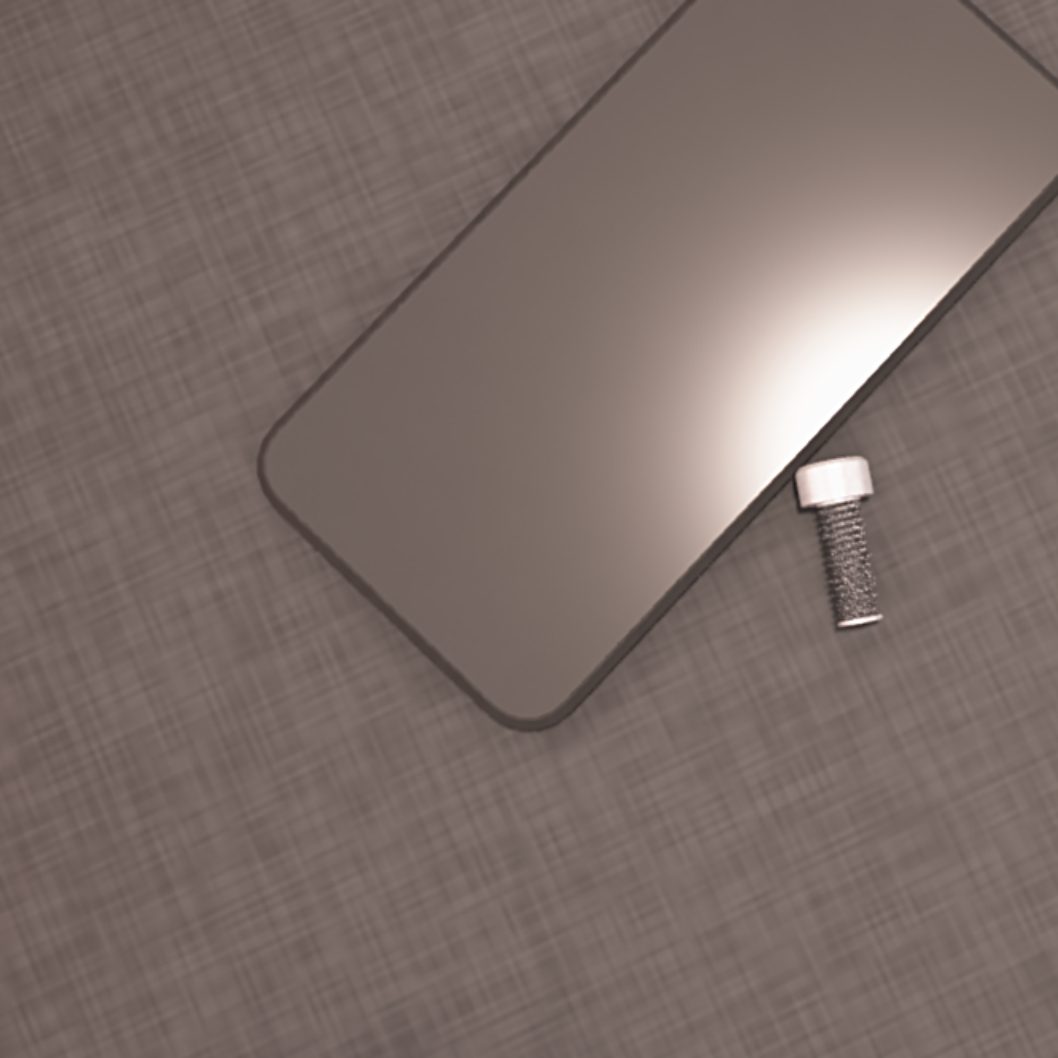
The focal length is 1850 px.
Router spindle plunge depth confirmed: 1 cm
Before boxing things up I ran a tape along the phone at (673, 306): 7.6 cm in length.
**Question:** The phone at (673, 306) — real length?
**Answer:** 7.6 cm.

